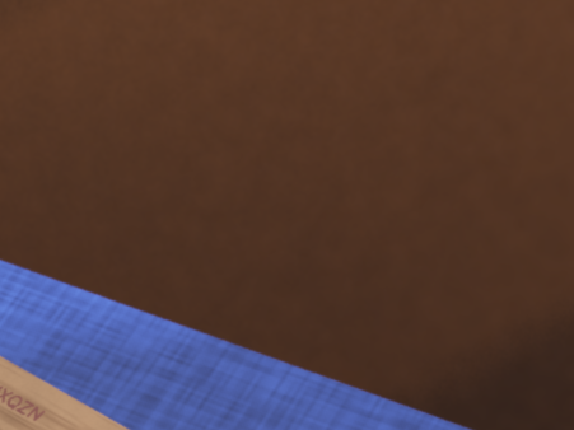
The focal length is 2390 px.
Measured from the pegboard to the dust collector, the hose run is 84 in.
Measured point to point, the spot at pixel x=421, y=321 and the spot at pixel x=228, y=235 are 4.7 in apart.
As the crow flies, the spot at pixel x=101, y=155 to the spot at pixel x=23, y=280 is 17.6 in.
